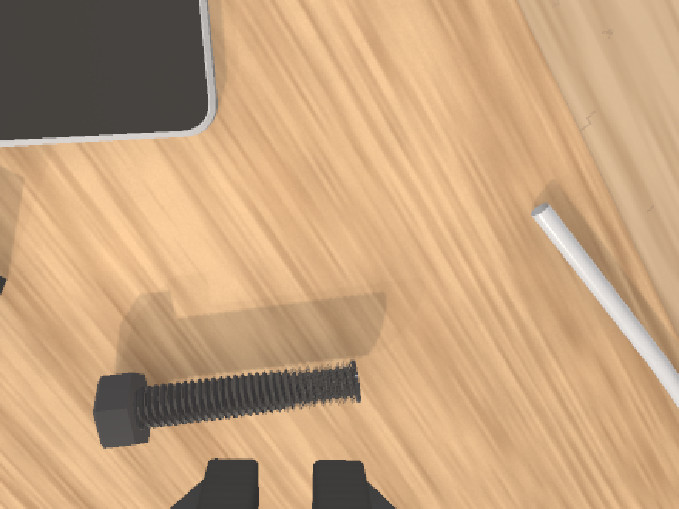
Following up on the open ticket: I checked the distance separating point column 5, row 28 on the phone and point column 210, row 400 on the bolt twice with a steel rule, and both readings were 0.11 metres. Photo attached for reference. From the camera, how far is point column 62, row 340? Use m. 0.168 metres
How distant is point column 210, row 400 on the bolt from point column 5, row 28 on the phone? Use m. 0.11 metres
